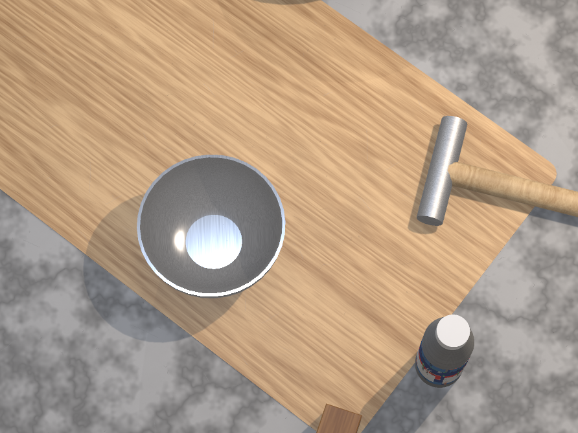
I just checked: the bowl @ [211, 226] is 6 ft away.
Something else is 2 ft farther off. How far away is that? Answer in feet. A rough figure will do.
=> 8 ft
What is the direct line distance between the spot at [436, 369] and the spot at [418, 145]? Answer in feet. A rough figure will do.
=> 1 ft
